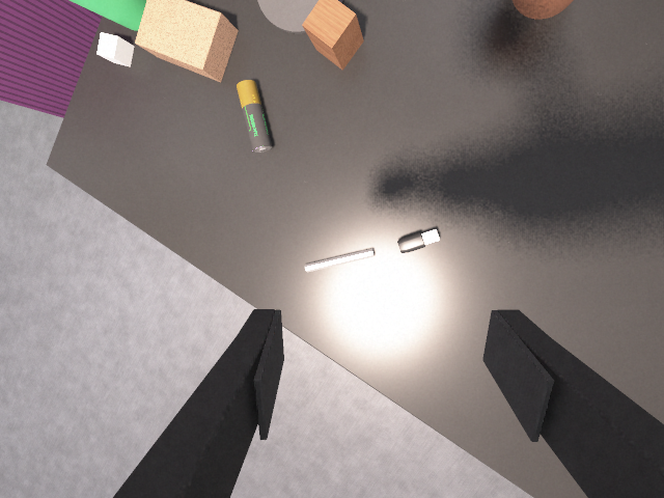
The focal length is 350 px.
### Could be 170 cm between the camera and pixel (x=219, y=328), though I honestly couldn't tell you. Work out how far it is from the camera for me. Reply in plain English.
Relative to the camera, pixel (x=219, y=328) sits at a depth of 149.8 cm.

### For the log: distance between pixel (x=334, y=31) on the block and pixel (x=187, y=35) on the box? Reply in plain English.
In the real scene, pixel (x=334, y=31) on the block and pixel (x=187, y=35) on the box are separated by 15.7 cm, point to point.

